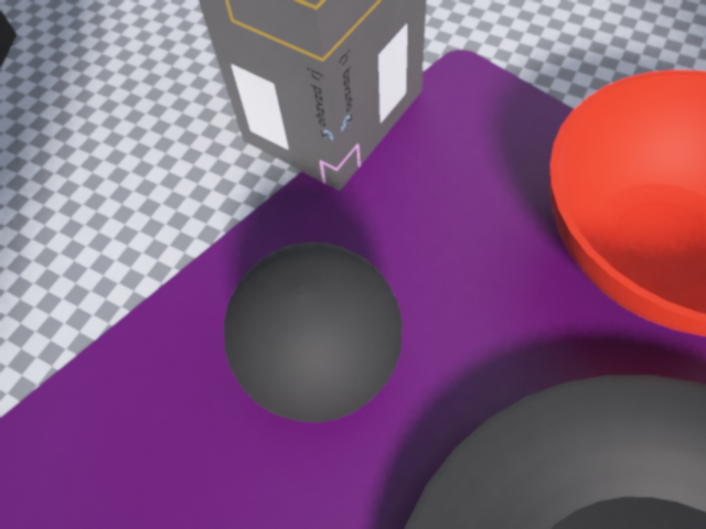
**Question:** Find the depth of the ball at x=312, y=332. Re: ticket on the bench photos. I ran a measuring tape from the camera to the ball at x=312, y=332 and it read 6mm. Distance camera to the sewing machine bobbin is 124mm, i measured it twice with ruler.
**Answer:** 6mm can't be right. It looks like about 196mm.

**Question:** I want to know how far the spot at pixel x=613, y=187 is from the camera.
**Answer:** 285mm

